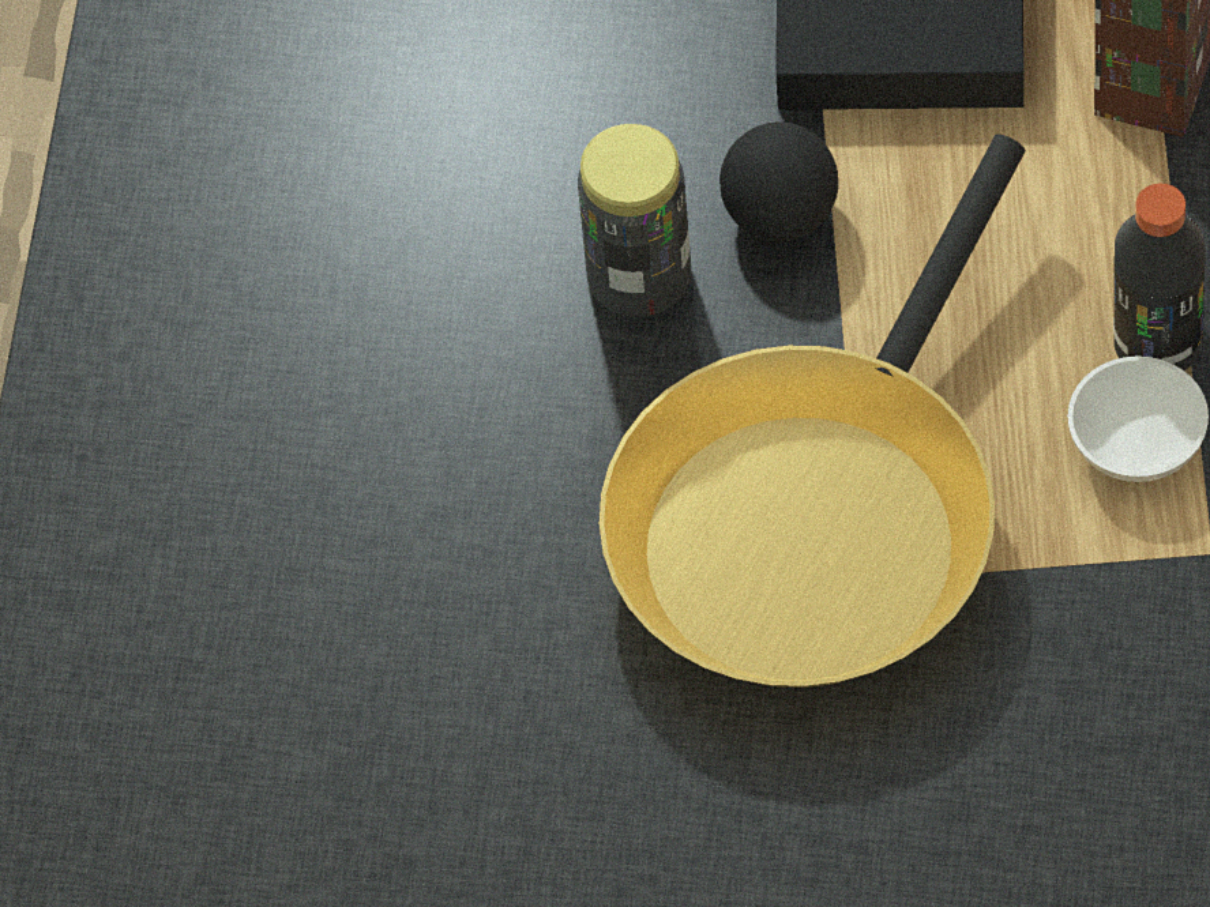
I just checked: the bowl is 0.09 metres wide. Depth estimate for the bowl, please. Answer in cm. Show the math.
Real span ≈ 9.0 cm (from the question)
Edge pixels: (1068, 419), (1207, 419)
Apparent span = 1207 − 1068 = 139 px
Focal length ≈ 7870 px
Distance = focal length × real span / apparent span = 7870 × 9.0 / 139 = 509.6 cm
